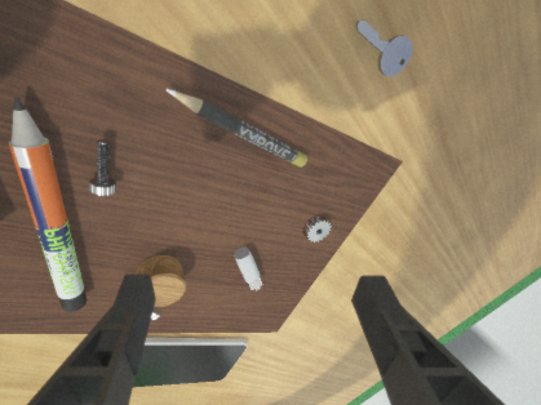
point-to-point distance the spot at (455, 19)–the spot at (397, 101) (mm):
56
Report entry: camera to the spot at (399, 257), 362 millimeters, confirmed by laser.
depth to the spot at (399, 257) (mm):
362
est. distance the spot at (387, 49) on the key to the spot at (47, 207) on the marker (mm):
224
